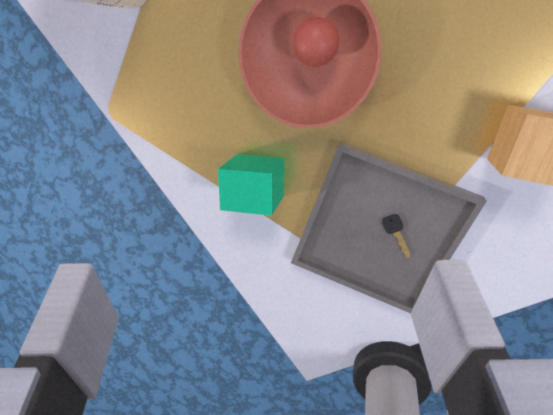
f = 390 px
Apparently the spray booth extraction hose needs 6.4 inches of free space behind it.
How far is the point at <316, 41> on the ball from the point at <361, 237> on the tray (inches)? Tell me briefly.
roughly 8 inches
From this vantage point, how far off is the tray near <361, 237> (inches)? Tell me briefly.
That's 16.6 inches.
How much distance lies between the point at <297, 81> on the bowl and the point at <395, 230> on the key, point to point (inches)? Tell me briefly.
I'd say 7 inches.
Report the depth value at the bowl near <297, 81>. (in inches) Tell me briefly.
Its depth is about 14.7 inches.
